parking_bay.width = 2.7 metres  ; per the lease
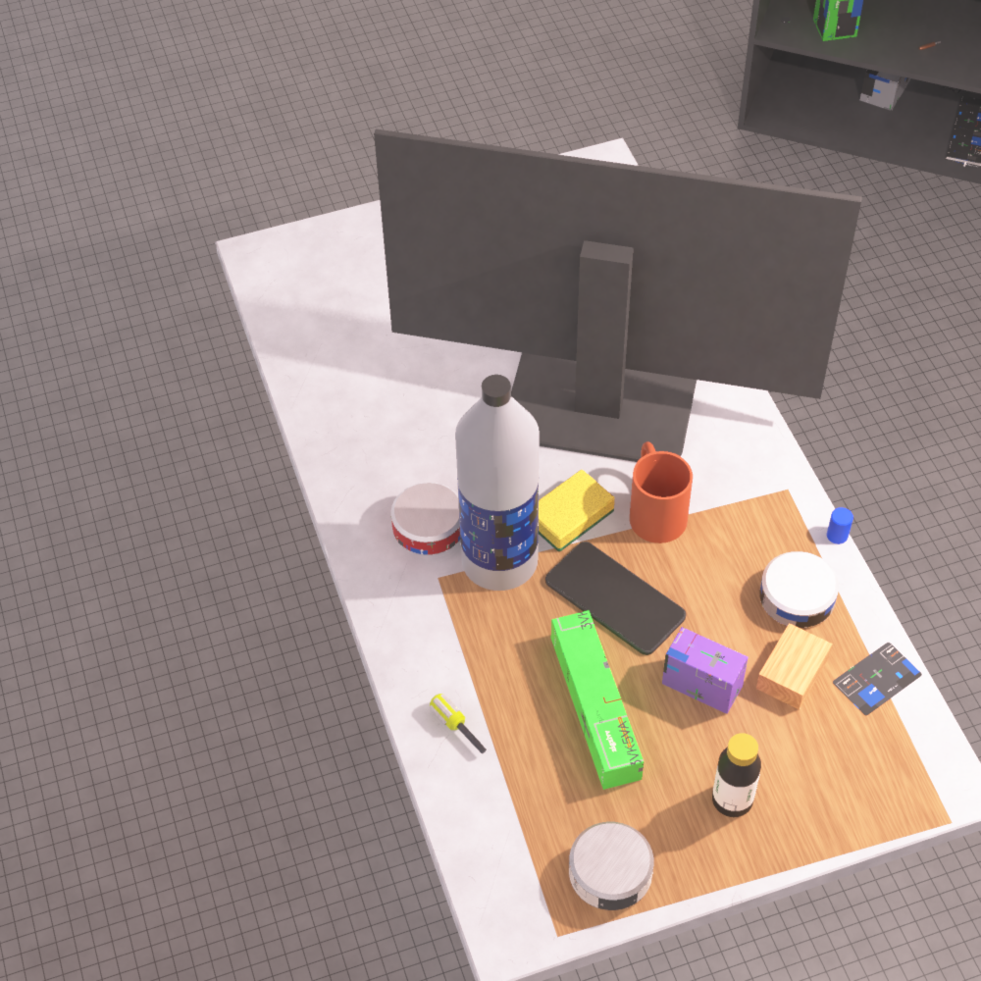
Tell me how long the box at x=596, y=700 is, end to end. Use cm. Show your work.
Distance ≈ 192.9 cm
Opposite edges: (568, 615), (626, 783)
Apparent size = √((626 - 568)² + (783 - 615)²) = 178 px
Focal length ≈ 1800 px
True size = distance · apparent size / focal length = 192.9 · 178 / 1800 = 19.1 cm
